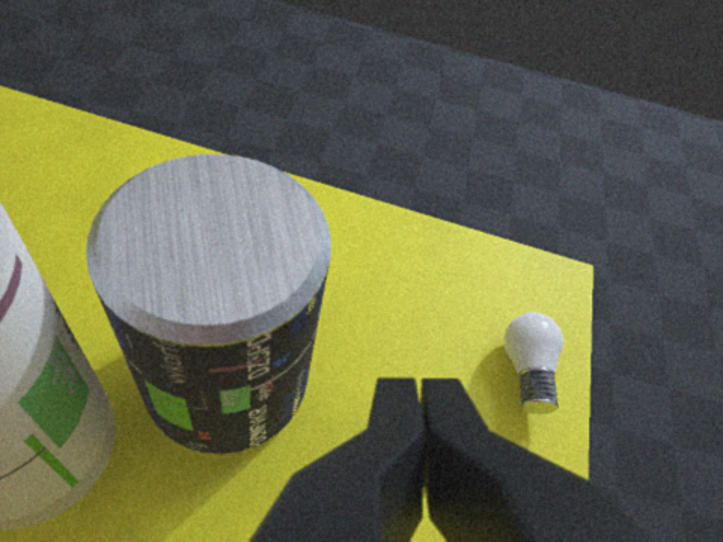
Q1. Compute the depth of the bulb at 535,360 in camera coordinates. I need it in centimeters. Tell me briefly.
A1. It's about 26.8 centimetres away.

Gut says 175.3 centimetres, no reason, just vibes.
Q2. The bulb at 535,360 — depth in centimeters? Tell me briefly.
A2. Roughly 26.8 centimetres.

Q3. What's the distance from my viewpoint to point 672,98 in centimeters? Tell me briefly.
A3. 199 centimetres from the camera.

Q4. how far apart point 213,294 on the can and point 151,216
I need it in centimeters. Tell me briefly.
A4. About 3.5 centimetres, straight-line.

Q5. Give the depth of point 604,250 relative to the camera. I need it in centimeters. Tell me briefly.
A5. Depth: 34.9 centimetres.

